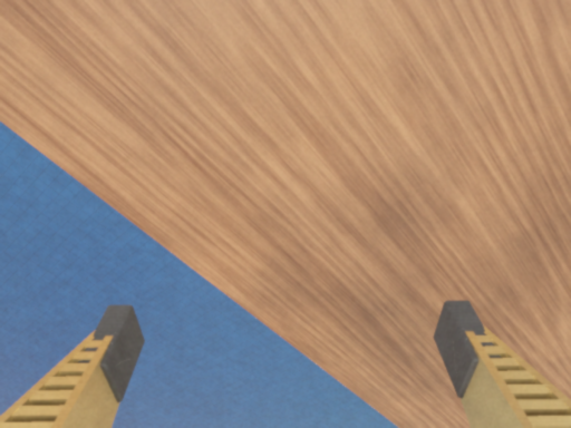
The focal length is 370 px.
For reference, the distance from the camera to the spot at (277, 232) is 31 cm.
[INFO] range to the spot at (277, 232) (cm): 31
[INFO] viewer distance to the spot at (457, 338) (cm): 10.5
